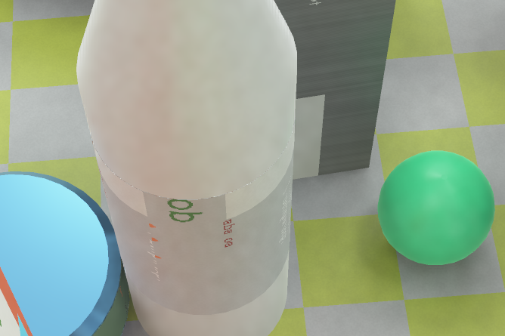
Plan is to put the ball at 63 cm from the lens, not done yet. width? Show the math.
Distance from the camera ≈ 38.5 cm
Edge pixels: (377, 208), (494, 208)
Apparent span = 494 − 377 = 117 px
Focal length ≈ 1060 px
Physical span = distance from the camera × apparent span / focal length = 38.5 × 117 / 1060 = 4.2 cm
